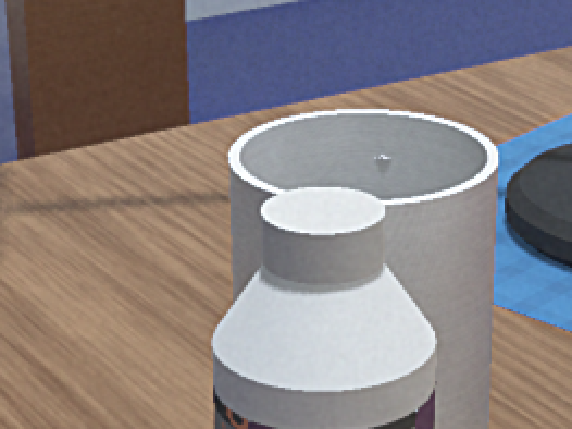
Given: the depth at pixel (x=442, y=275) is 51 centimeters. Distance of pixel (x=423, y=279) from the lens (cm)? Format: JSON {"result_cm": 50.7}
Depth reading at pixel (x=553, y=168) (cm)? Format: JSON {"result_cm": 72.8}
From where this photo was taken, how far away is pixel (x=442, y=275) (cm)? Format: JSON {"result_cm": 51}
